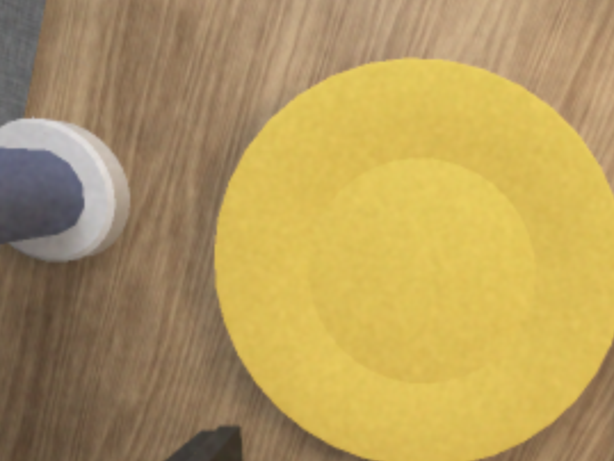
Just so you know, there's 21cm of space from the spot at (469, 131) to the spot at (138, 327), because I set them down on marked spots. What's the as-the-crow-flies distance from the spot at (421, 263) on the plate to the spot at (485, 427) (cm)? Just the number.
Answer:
9.6
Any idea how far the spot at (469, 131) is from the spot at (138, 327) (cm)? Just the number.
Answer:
21
